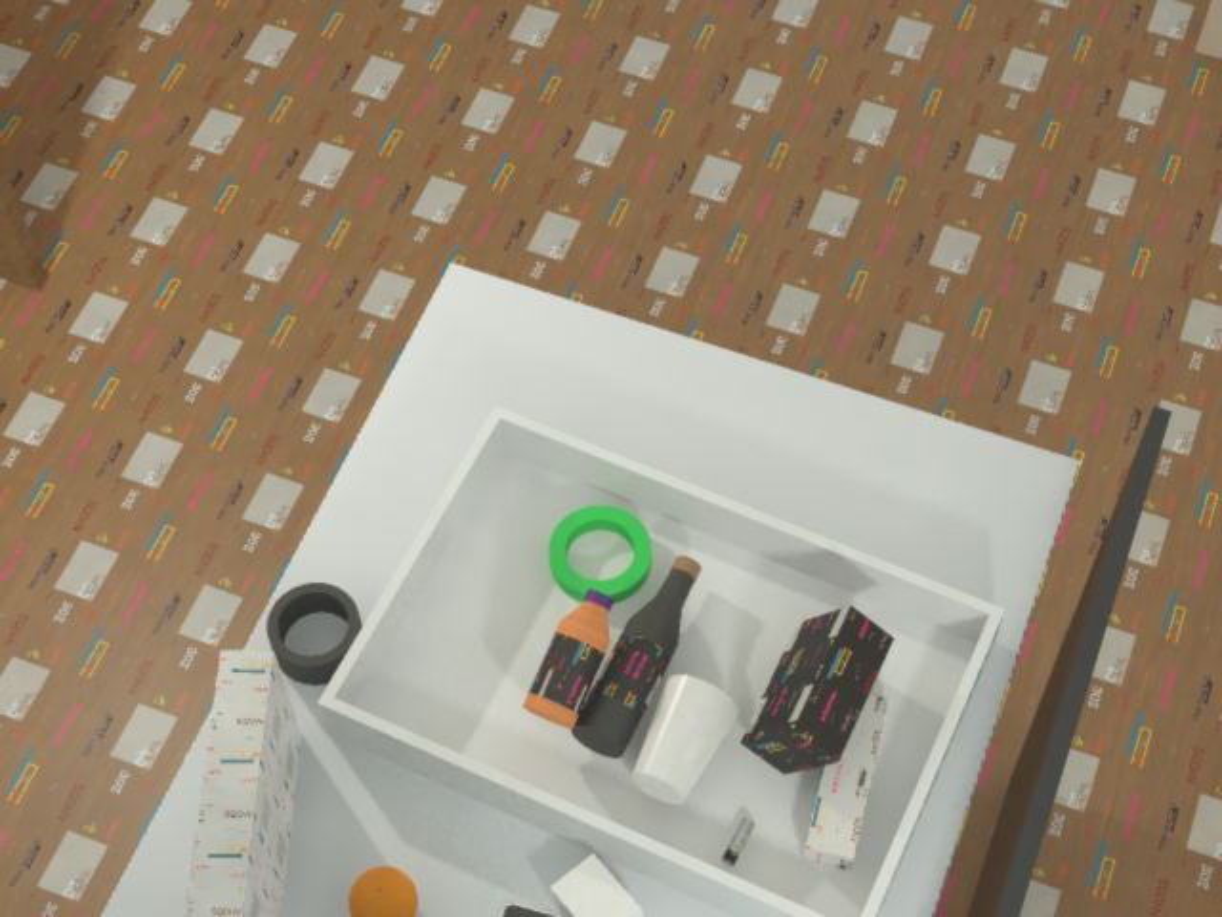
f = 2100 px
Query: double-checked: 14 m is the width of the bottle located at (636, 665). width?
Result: About 0.06 m, going by the photo. Is 14 m a typo?
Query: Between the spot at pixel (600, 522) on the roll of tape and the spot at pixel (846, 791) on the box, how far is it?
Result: About 0.41 m.
